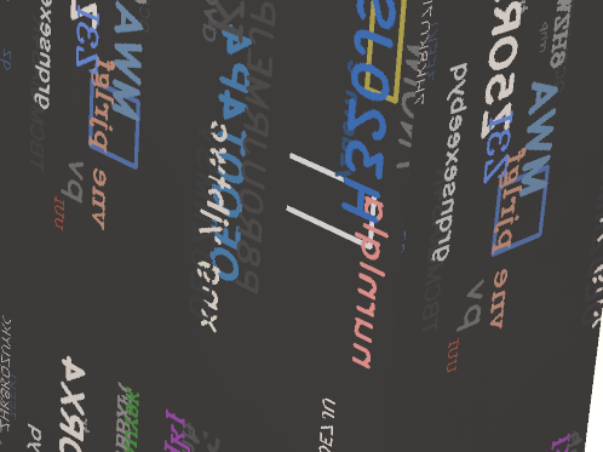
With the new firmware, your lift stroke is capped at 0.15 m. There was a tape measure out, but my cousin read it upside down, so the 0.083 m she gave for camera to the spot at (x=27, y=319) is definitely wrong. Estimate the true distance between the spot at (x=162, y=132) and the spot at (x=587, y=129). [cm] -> About 7.8 cm
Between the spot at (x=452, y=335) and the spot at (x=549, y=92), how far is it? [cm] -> About 4.6 cm
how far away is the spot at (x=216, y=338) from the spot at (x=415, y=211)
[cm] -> About 6 cm
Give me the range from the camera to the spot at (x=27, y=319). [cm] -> About 50.2 cm
